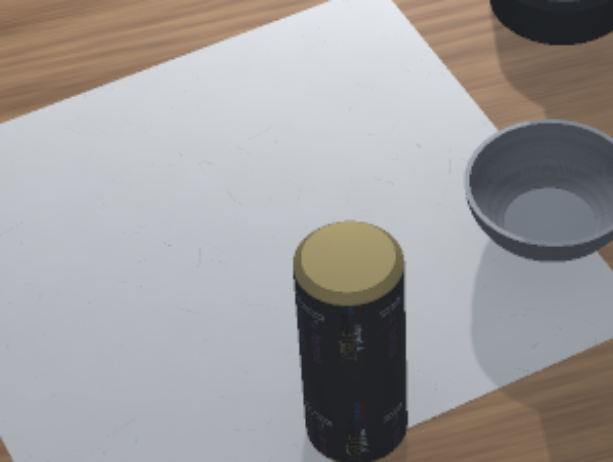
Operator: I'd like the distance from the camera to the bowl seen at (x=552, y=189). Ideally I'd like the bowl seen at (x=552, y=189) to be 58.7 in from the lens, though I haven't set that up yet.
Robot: Estimated at 47.7 in.
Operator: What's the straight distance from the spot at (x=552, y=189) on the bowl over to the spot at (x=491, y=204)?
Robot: Just about 1.6 in.
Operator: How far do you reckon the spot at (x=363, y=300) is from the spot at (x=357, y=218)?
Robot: ~8.6 in
